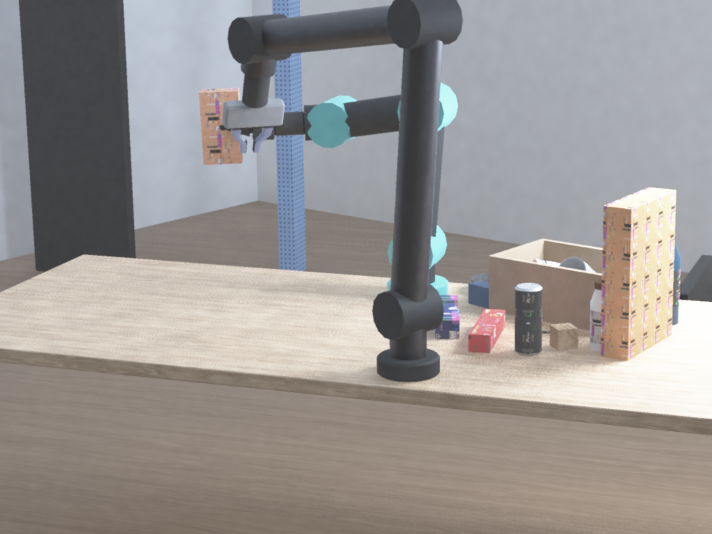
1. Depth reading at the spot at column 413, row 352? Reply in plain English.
The spot at column 413, row 352 sits about 3.12 m away.
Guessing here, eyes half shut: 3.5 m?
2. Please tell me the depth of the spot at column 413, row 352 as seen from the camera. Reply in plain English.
The depth is 3.12 m.
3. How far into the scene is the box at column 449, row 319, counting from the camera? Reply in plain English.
Estimated at 3.38 m.
